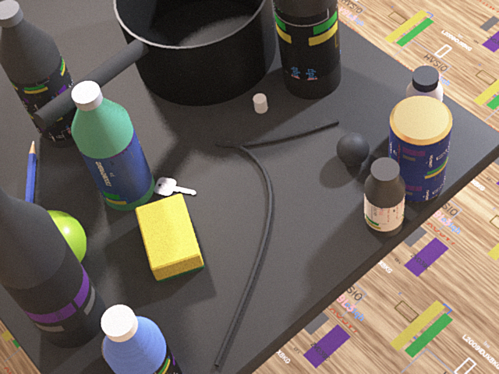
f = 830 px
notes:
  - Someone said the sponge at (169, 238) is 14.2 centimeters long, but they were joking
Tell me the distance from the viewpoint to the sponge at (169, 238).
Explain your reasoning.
Actual size ≈ 9.2 cm
Edges: (157, 201), (180, 276)
Size in the image = √((180 − 157)² + (276 − 201)²) = 78 px
Depth = focal length × actual size ÷ size in the image = 830 × 9.2 ÷ 78 = 97.9 cm
